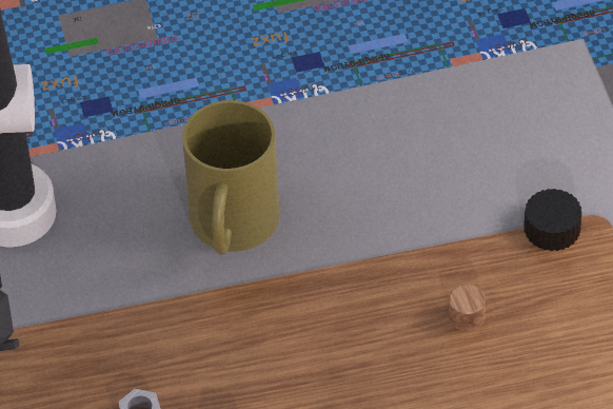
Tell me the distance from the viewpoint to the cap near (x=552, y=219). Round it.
Seen from the camera, the cap near (x=552, y=219) lies at a depth of 243 cm.
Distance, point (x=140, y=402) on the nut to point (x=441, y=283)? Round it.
Going straight from point (x=140, y=402) on the nut to point (x=441, y=283) covers 29 cm.
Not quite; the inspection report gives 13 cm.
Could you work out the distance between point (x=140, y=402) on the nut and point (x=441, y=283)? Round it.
Going straight from point (x=140, y=402) on the nut to point (x=441, y=283) covers 13 cm.
